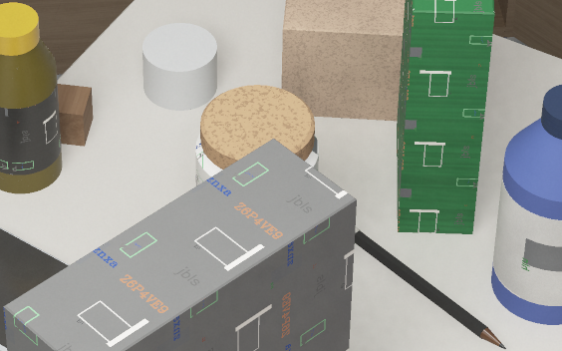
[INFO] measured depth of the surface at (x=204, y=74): 58.2 inches.
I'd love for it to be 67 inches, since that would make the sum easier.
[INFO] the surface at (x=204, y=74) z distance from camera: 58.2 inches.
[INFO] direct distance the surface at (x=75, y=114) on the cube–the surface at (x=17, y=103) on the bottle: 2.7 inches.
